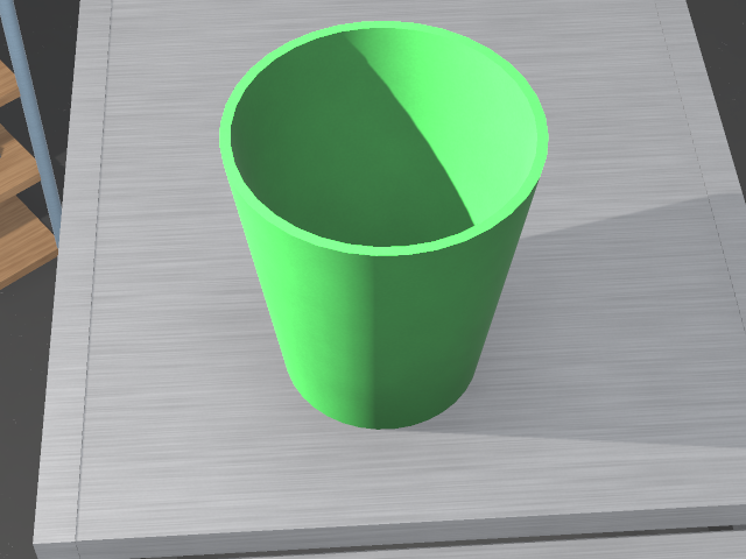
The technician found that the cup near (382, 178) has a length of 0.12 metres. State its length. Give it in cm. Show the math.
Real span = 12.0 cm, as given
There's nothing to calculate: the length is 12.0 cm.
